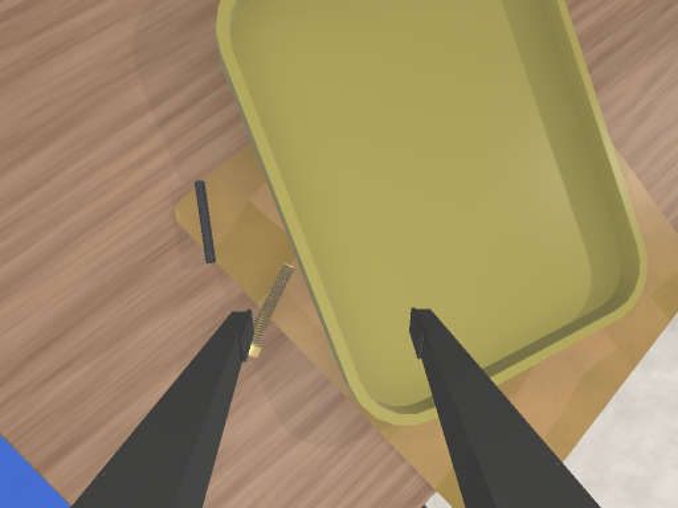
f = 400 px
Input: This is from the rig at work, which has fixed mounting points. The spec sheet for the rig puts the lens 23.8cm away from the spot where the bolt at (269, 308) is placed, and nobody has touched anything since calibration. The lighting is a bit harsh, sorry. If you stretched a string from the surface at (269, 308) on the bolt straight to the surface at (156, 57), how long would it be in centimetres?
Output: 16.4
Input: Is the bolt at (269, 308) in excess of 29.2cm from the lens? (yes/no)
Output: no
